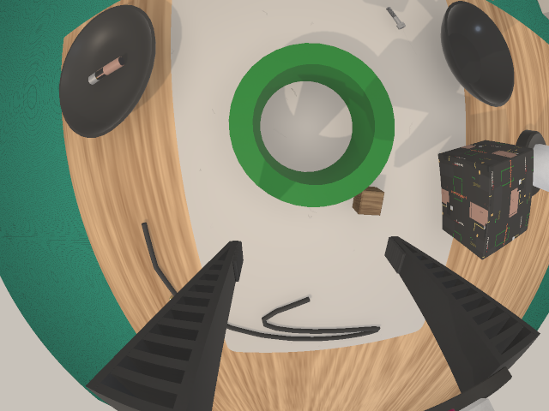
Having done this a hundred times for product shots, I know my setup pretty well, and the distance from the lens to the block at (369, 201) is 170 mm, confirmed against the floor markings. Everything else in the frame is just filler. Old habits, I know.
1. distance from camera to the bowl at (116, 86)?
The depth is 158 mm.
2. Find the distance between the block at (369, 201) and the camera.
No need to estimate: it's 170 mm.
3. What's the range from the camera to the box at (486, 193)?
117 mm from the camera.
